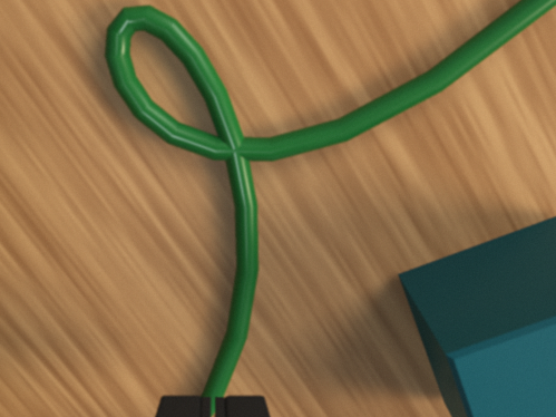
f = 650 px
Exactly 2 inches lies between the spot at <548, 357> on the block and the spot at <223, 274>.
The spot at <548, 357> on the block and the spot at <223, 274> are 2 inches apart.
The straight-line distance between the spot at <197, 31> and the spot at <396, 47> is 1.2 inches.
